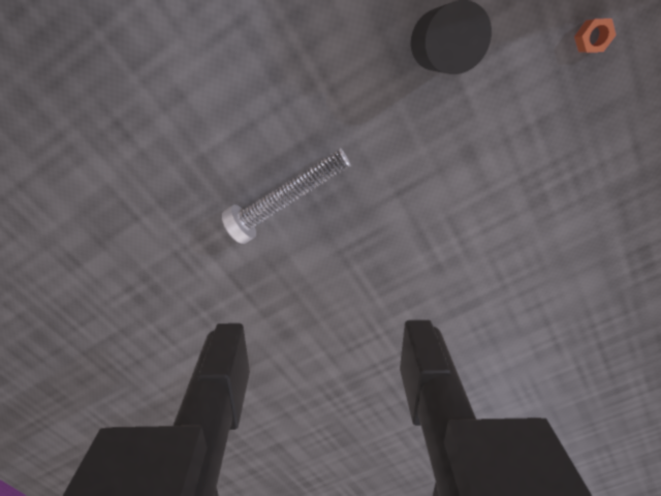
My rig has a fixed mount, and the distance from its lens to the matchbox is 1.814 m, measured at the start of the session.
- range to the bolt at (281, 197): 0.147 m
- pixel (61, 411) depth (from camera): 0.212 m
